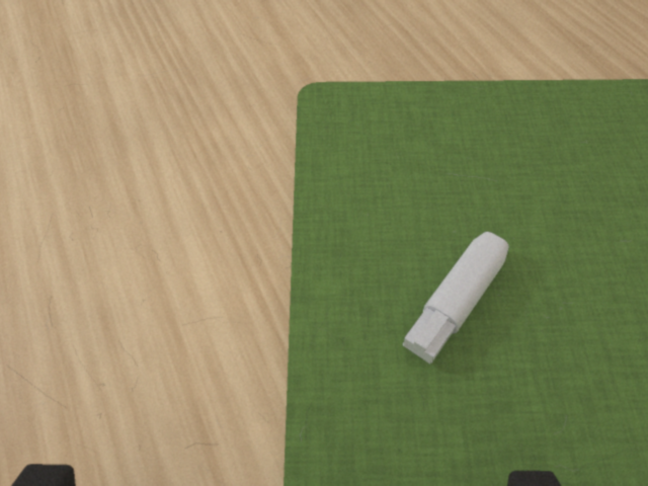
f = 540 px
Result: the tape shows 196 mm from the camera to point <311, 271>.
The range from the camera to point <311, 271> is 196 mm.
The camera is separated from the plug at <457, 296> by 176 mm.
